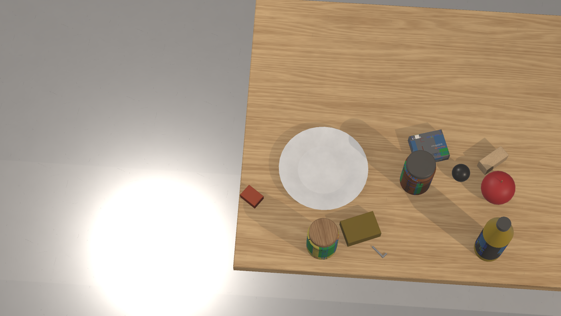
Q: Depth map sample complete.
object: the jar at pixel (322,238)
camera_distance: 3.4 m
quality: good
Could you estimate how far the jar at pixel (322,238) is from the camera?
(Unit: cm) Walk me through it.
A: Distance from the camera ≈ 340.0 cm (given)
There's nothing to calculate: the depth is 340.0 cm.
